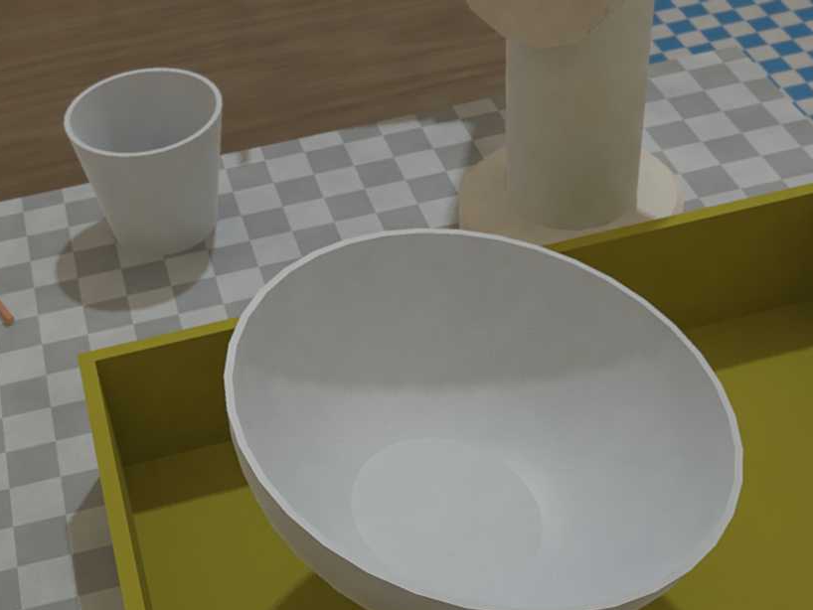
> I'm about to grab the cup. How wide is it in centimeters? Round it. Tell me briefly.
The cup has a width of 8 centimeters.
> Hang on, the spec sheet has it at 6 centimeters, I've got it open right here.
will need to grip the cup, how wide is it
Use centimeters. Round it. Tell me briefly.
For the cup, the width is 6 centimeters.
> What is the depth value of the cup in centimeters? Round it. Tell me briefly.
The camera is separated from the cup by 59 centimeters.
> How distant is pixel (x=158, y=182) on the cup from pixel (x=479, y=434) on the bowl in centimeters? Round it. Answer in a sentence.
Taking depth into account, pixel (x=479, y=434) on the bowl and pixel (x=158, y=182) on the cup are 20 centimeters apart.
